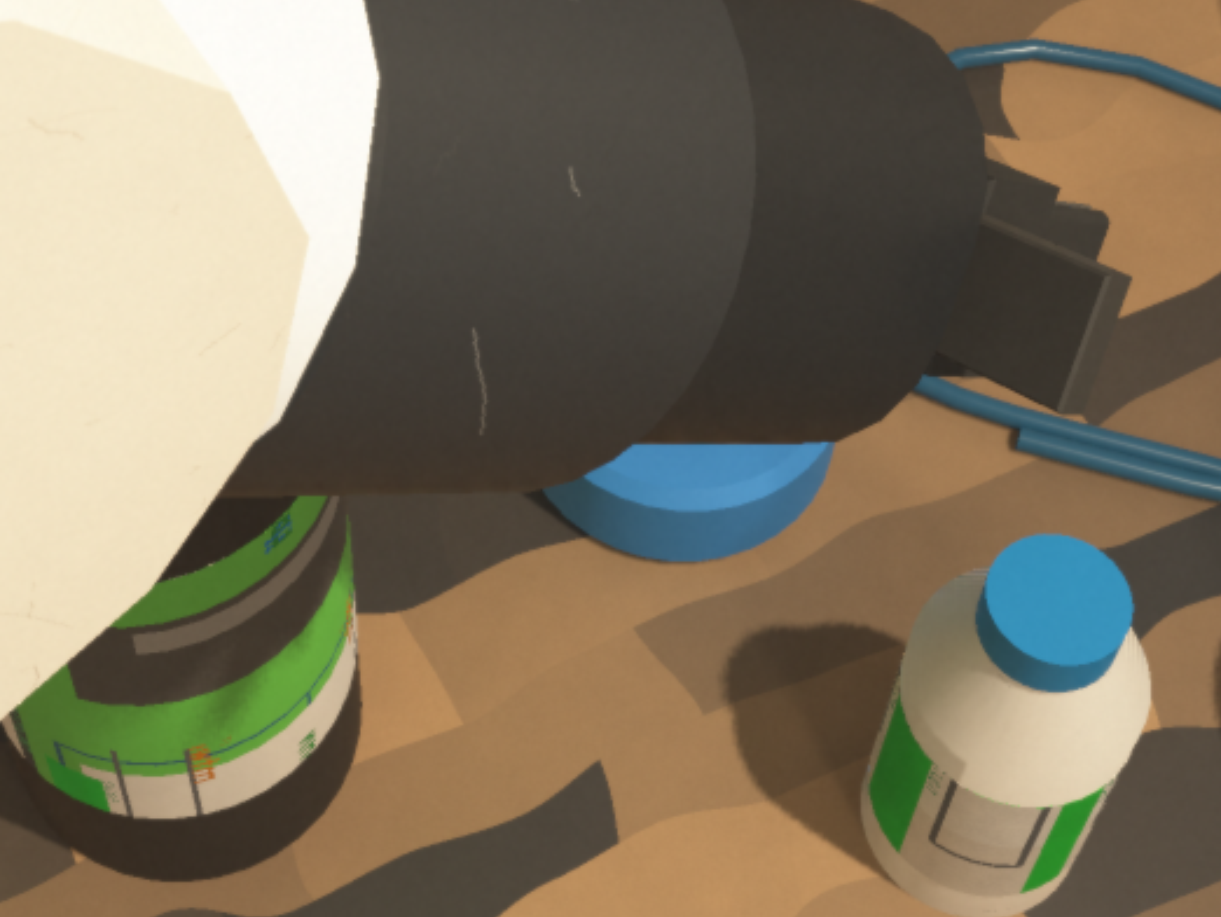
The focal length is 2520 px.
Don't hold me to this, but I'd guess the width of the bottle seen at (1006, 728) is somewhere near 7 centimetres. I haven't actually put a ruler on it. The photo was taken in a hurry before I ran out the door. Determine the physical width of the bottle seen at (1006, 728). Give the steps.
Depth ≈ 54.3 cm
Endpoints: (898, 670), (1114, 778)
Apparent size = √((1114 - 898)² + (778 - 670)²) = 241 px
Physical size = depth × apparent size / focal length = 54.3 × 241 / 2520 = 5.2 cm
